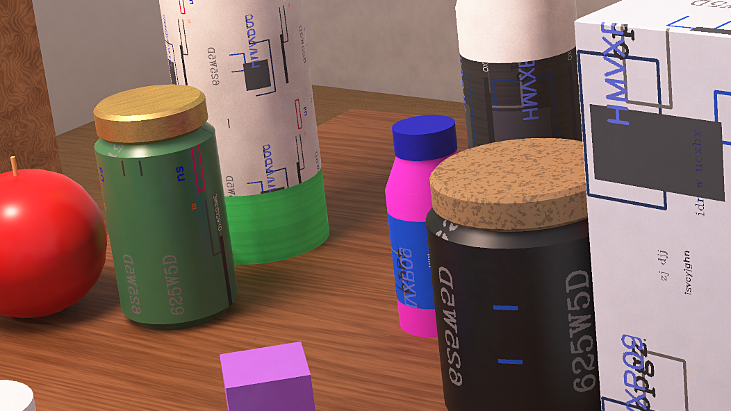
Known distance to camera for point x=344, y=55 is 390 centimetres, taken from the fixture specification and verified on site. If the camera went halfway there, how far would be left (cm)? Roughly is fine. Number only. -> 195
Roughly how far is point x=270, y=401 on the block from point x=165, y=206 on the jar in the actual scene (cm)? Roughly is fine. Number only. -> 14
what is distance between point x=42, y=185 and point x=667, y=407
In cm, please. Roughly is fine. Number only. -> 36
